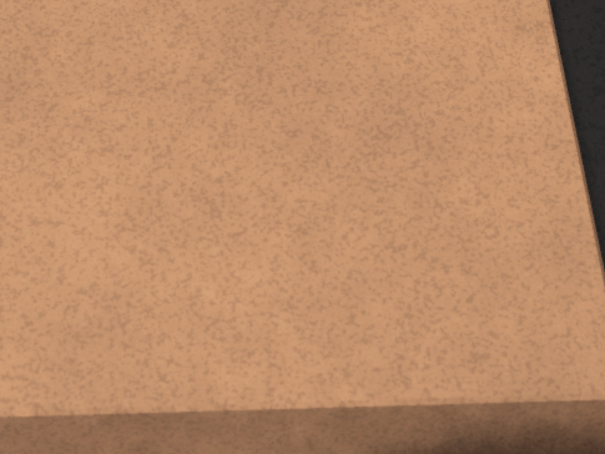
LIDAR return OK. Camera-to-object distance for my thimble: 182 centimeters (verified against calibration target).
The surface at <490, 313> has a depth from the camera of 36.9 centimeters.
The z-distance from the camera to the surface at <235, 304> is 36.7 centimeters.
